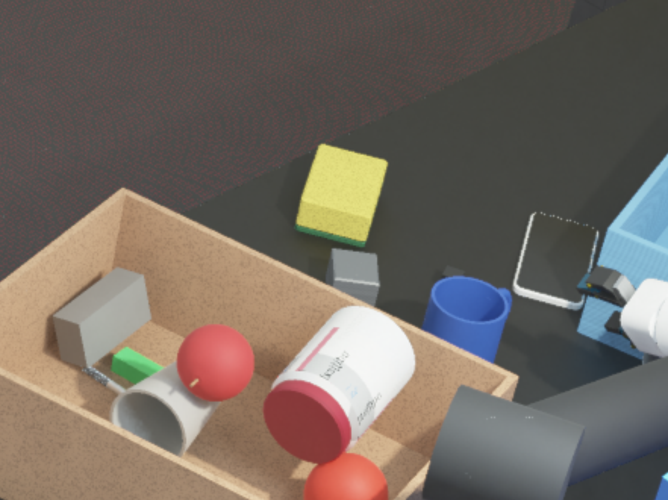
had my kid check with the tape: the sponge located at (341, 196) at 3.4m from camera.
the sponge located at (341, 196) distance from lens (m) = 3.4
